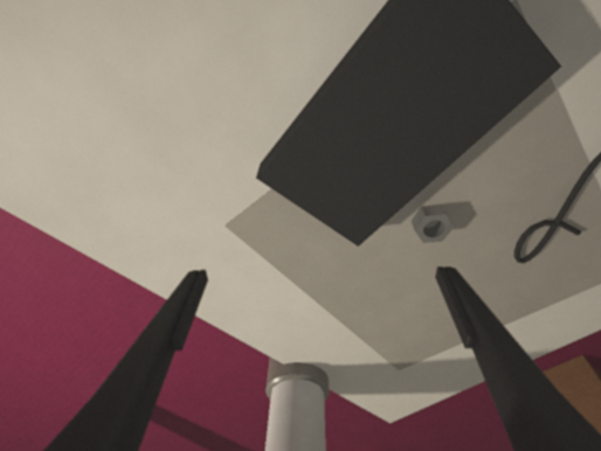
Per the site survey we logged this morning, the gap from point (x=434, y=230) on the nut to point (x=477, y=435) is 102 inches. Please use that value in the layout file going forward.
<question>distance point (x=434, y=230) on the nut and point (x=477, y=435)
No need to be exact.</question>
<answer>102 inches</answer>
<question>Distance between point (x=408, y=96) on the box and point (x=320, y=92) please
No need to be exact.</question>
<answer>3 inches</answer>
